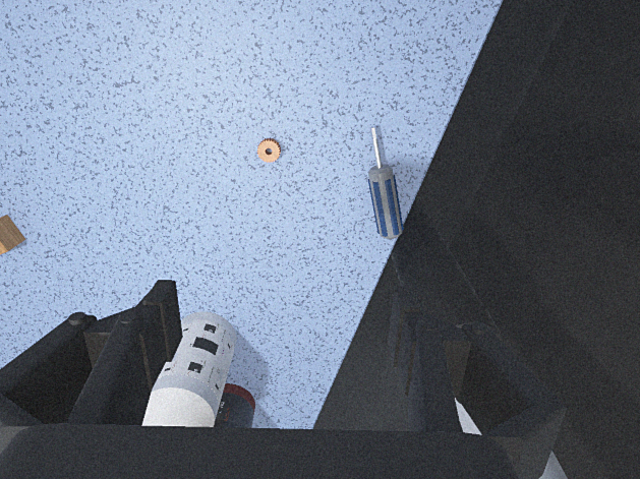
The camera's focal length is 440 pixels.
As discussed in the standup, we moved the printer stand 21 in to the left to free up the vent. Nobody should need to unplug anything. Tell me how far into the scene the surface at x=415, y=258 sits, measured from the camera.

About 24.6 in.

